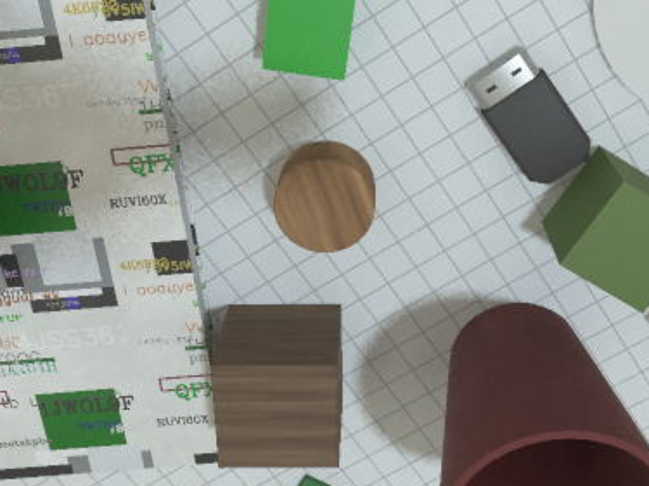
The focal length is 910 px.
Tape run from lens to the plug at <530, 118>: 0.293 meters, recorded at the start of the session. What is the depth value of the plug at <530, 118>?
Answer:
0.293 meters
